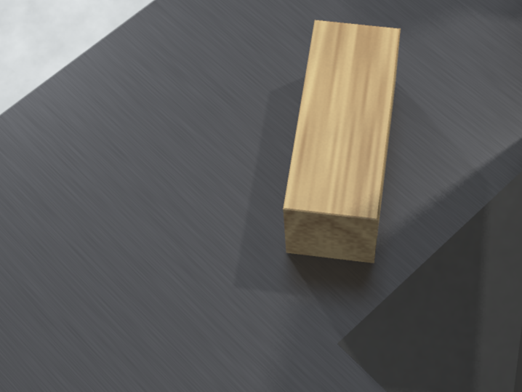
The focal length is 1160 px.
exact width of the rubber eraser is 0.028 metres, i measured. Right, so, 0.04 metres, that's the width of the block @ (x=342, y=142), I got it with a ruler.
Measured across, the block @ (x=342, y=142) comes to 0.04 metres.
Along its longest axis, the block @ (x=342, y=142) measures 0.11 metres.
